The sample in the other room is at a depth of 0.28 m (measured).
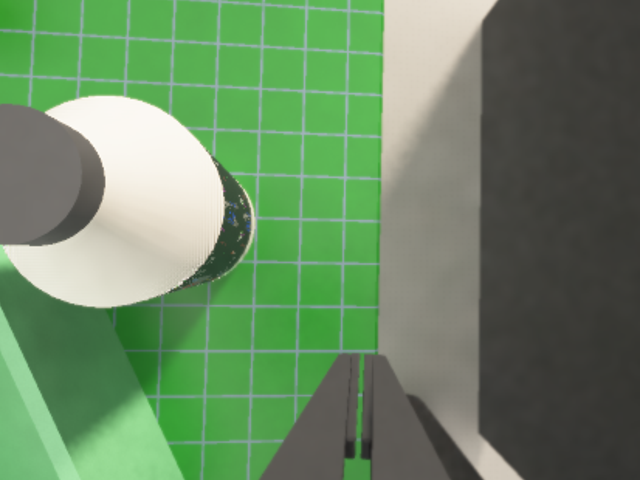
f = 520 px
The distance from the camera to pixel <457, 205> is 1.132 m.
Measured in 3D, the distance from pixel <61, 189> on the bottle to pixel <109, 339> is 0.183 m.
